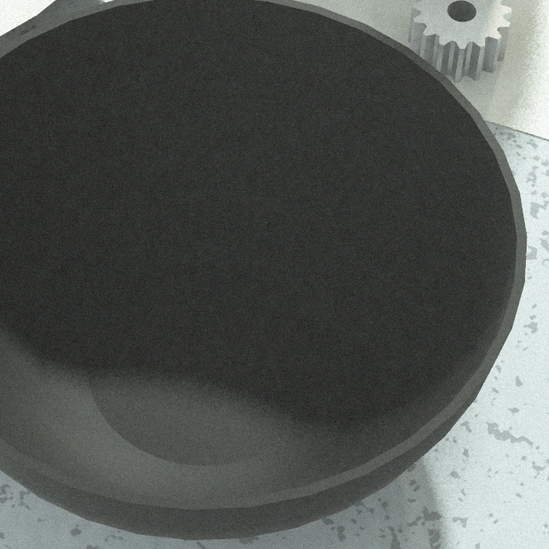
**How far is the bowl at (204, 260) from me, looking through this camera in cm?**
about 68.2 cm

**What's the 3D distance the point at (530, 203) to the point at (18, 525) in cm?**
about 21.2 cm

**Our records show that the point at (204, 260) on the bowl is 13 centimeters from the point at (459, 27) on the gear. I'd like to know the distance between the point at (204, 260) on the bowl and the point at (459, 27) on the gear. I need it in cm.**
13 cm

